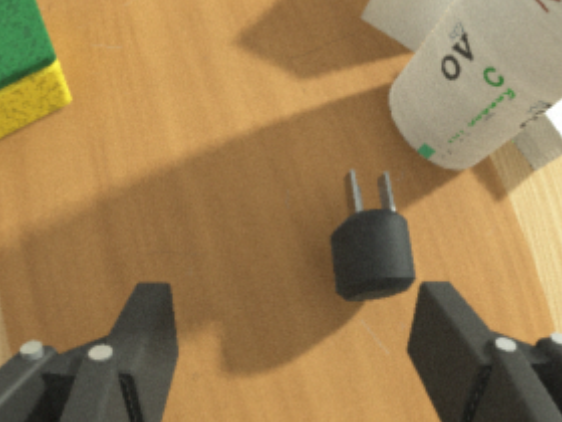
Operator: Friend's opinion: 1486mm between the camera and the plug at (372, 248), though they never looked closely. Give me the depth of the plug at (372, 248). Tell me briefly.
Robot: Along the camera's viewing axis, the plug at (372, 248) is 119mm out.
